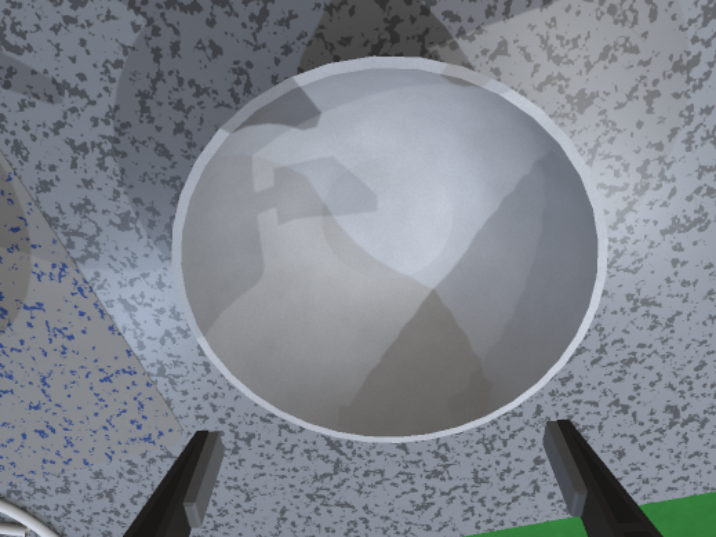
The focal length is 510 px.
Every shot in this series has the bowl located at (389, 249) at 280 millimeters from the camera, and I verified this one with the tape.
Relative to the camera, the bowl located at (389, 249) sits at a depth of 280 millimeters.
